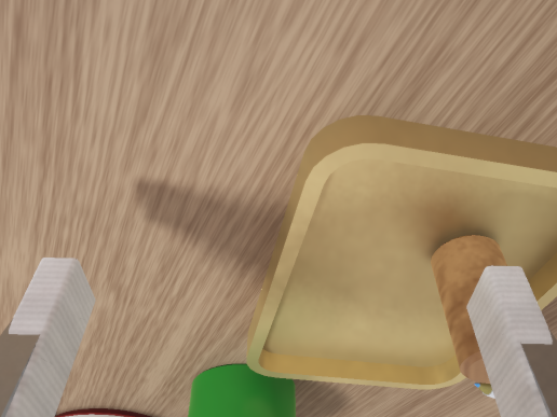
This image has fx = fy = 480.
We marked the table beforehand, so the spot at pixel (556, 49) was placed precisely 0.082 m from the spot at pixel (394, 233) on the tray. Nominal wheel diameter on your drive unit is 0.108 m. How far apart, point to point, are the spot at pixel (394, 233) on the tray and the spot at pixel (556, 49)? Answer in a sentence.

The spot at pixel (394, 233) on the tray and the spot at pixel (556, 49) are 0.082 m apart.

